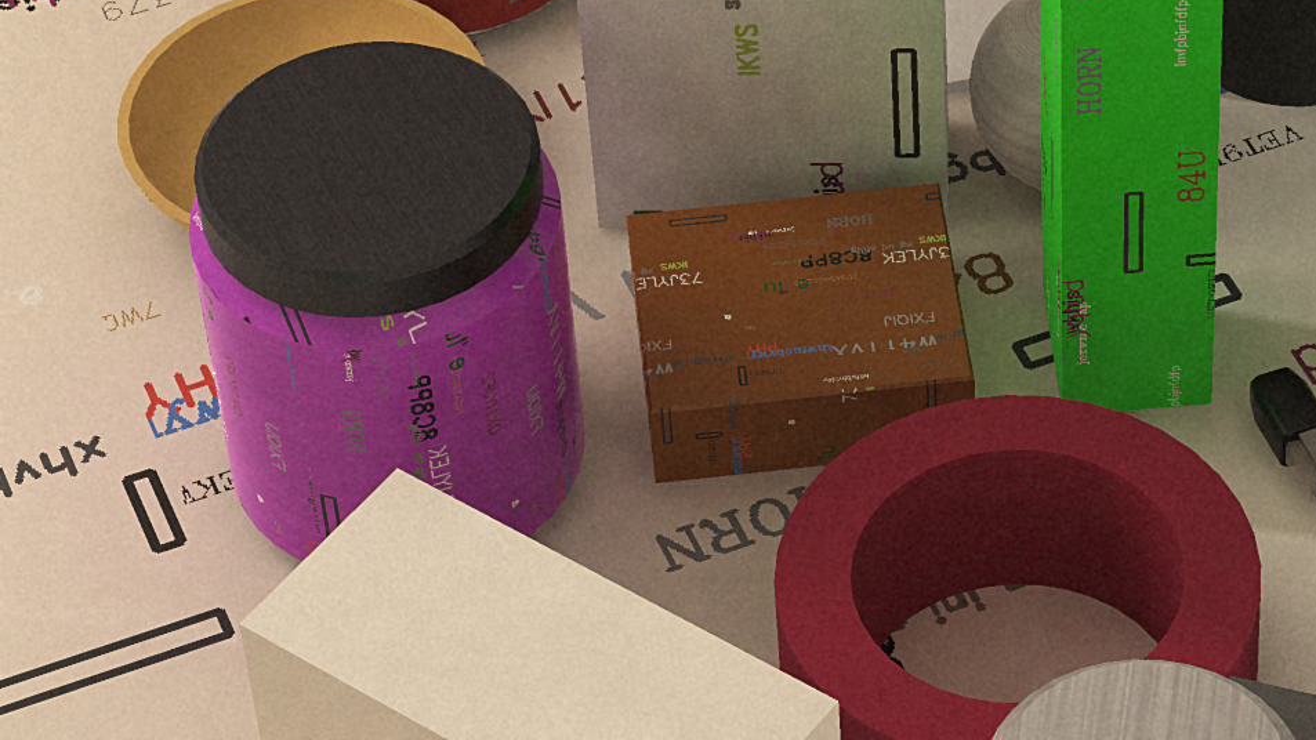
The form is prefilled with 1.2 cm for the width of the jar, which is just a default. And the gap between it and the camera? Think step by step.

Real size ≈ 8.5 cm
Edge pixels: (203, 314), (568, 276)
Size in pixels = √((568 - 203)² + (314 - 276)²) = 367 px
Focal length ≈ 5000 px
Depth = focal length · real size / size in pixels = 5000 · 8.5 / 367 = 115.8 cm
